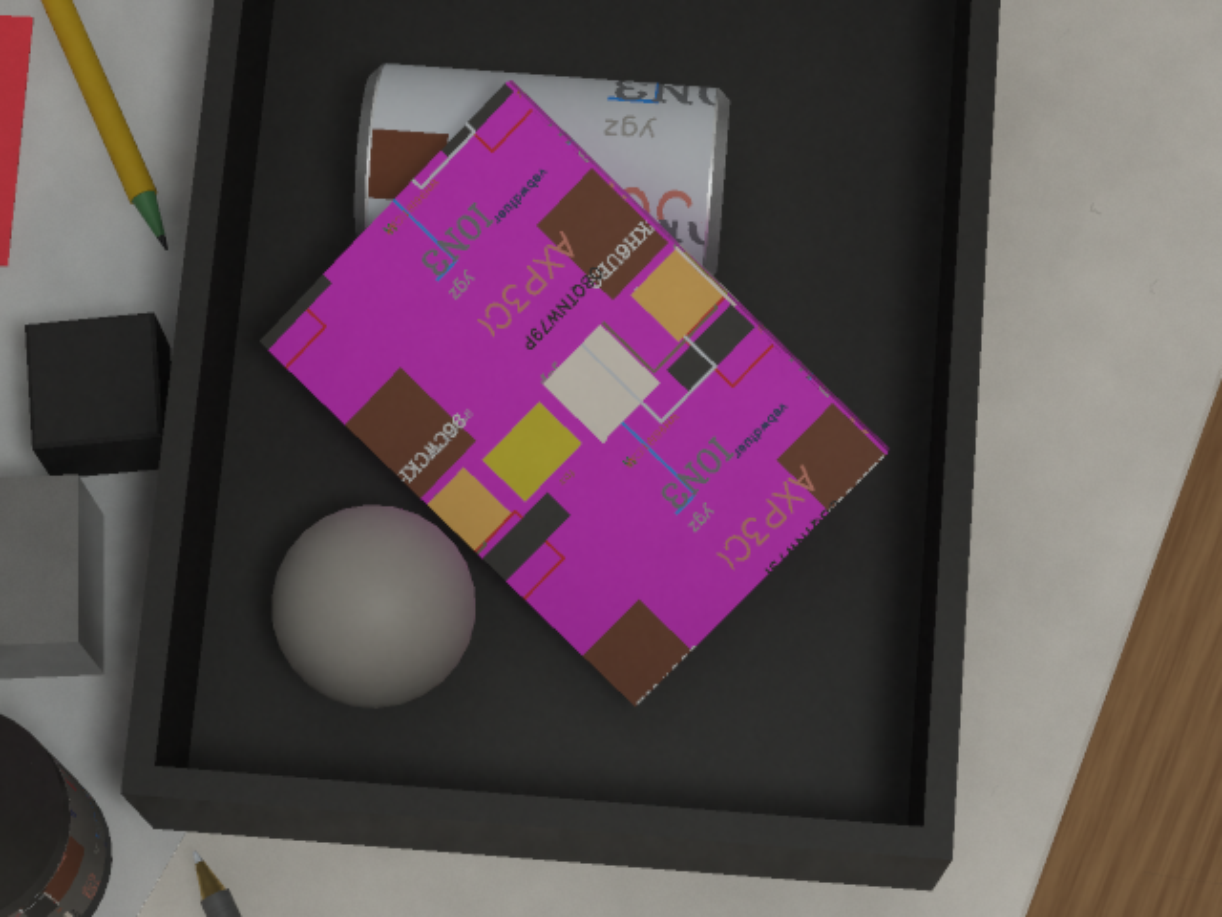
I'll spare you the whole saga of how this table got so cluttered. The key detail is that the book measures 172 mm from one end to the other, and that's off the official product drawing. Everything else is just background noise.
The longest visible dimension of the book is 172 mm.
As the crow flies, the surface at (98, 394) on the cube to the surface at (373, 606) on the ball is 124 mm.
